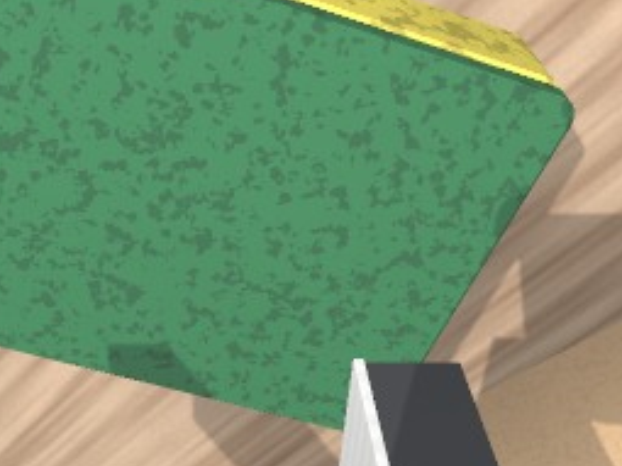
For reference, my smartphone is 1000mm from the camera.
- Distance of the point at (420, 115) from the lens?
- The depth is 134mm.
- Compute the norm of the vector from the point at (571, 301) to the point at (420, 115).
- ~77mm
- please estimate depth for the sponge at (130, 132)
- Roughly 130mm from the viewpoint.
